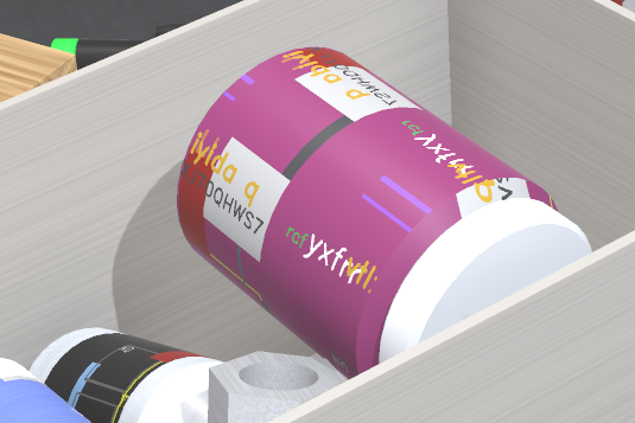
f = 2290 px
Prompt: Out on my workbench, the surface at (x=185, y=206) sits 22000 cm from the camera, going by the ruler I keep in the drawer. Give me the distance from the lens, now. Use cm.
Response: That 22000 cm doesn't fit this picture. I'd estimate 75.4 cm.

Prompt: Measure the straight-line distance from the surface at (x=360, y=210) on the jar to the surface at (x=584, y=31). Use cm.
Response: 15.5 cm

